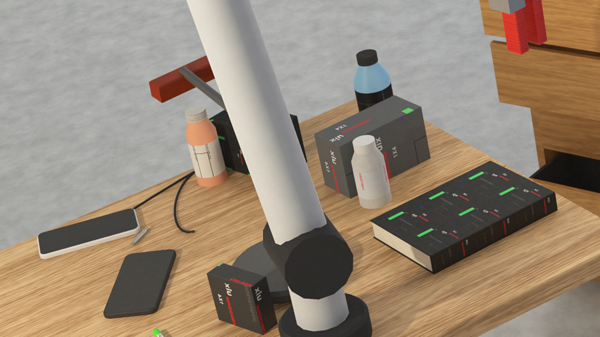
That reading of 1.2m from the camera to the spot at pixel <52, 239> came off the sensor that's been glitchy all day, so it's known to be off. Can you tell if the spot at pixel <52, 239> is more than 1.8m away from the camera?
yes
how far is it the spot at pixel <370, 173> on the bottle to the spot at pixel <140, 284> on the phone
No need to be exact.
0.3m
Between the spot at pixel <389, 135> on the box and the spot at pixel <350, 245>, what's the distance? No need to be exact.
0.2m
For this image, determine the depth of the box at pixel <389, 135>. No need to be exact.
2.3m
